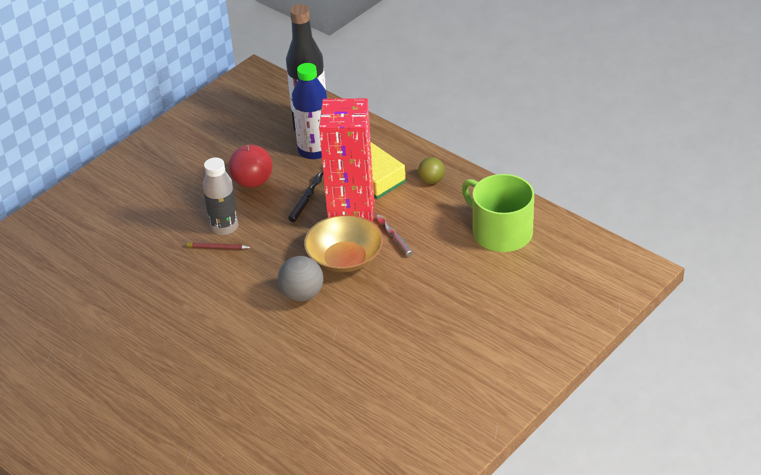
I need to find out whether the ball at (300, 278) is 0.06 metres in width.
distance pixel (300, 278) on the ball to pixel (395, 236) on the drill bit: 0.19 metres
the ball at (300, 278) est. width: 0.07 metres
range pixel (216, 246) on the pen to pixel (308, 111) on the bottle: 0.27 metres
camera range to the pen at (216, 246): 2.19 metres
